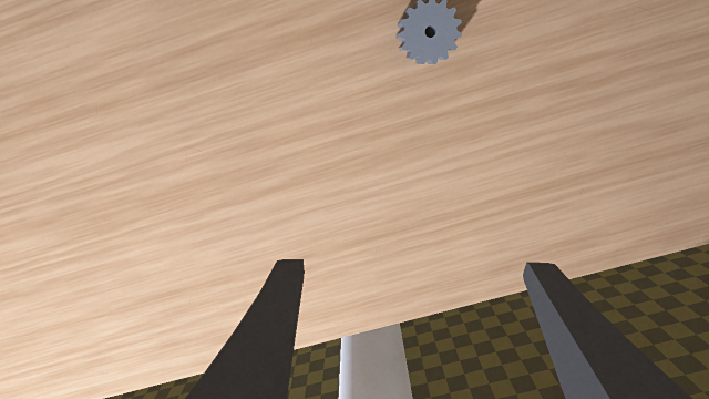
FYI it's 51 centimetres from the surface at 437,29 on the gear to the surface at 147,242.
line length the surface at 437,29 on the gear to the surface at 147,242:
51 centimetres
